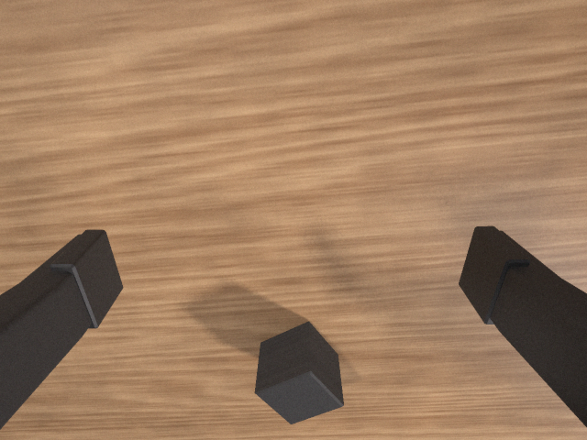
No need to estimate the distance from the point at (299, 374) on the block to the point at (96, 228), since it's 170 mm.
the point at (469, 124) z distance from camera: 194 mm.
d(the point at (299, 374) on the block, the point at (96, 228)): 170 mm.
